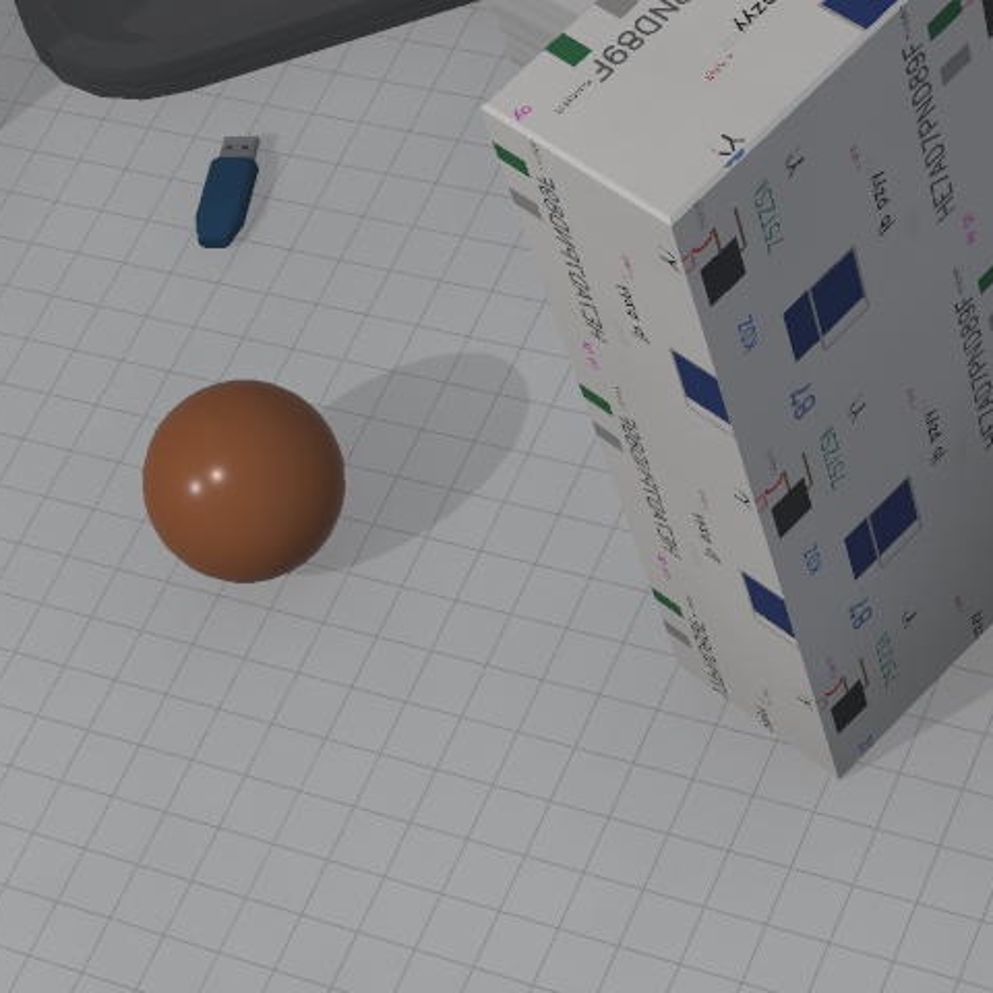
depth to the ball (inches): 26.3
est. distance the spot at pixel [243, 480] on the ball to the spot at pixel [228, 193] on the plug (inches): 4.1
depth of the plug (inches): 29.6
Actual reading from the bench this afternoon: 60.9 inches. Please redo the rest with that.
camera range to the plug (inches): 60.9
